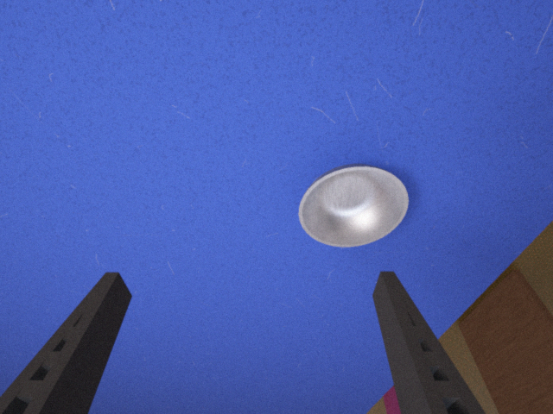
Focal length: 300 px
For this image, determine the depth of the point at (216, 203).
It's roughly 28.8 cm from the lens.
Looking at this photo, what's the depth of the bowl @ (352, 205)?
It's about 28.2 cm away.
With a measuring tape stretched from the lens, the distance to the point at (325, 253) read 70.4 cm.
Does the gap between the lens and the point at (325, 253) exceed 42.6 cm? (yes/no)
yes
